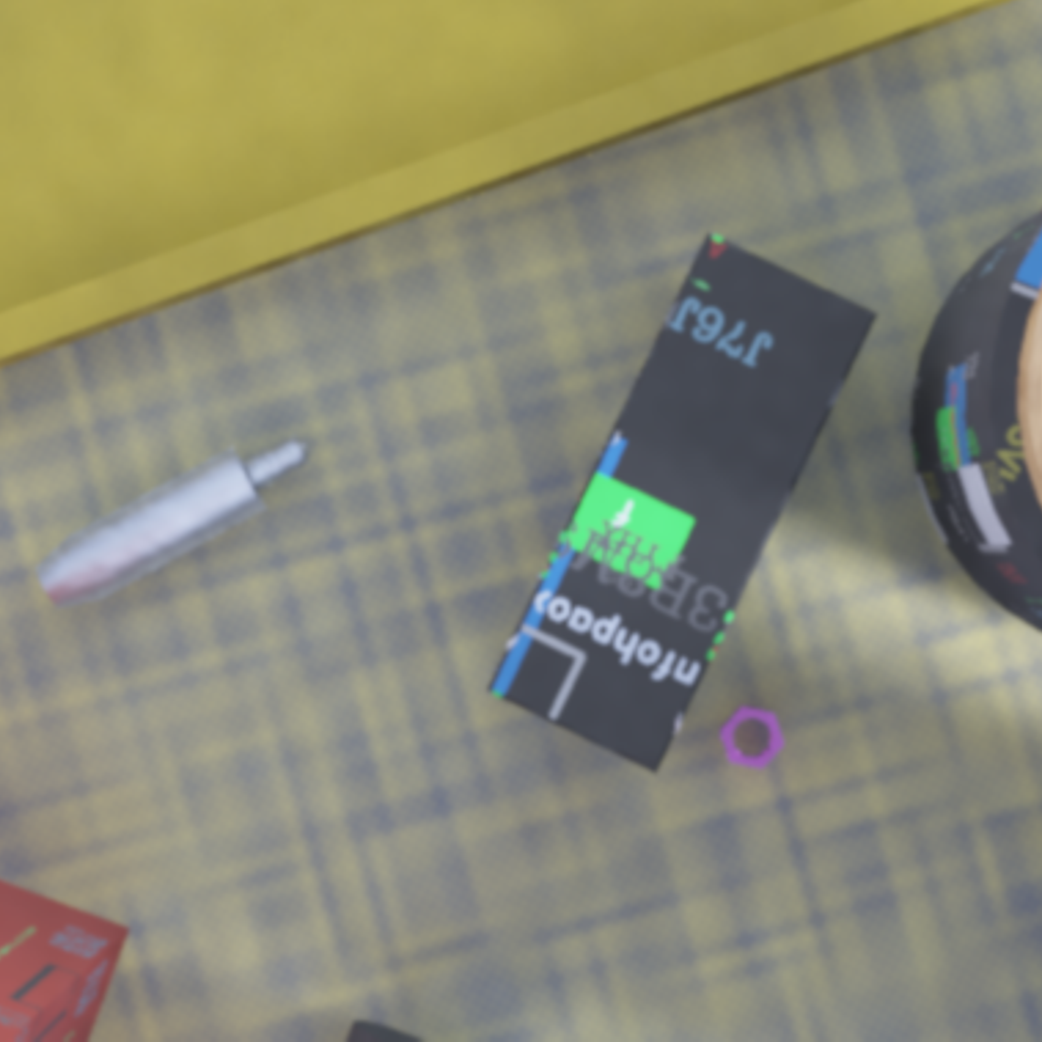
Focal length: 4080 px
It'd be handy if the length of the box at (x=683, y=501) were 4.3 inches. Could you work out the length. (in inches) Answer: 3.1 inches
